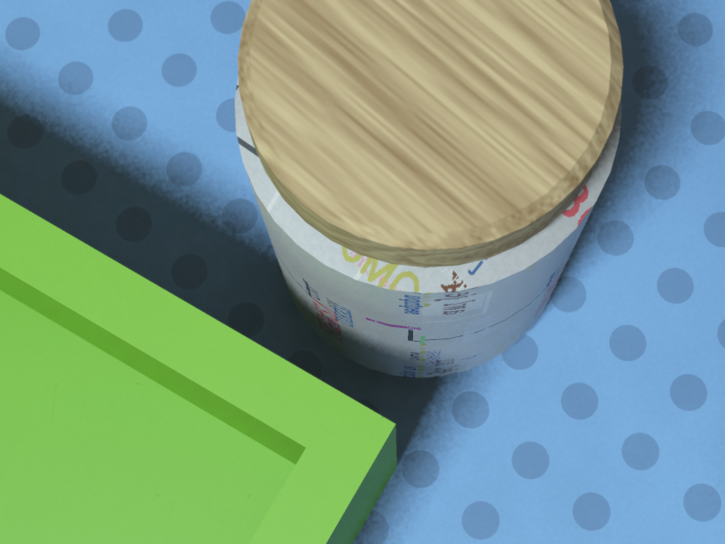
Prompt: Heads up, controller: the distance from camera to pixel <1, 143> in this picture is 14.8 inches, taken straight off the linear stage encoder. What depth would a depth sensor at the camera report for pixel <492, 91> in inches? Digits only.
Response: 9.5

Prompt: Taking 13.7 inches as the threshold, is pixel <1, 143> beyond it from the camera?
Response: yep

